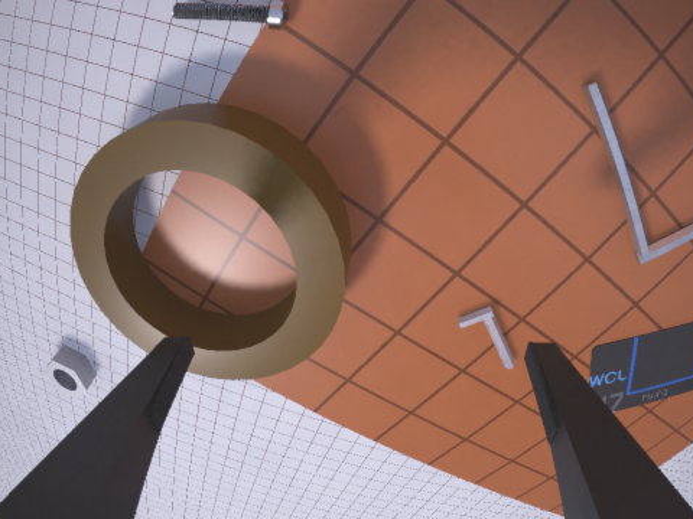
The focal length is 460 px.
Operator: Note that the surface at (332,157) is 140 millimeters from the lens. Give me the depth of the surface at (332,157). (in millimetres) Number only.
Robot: 140
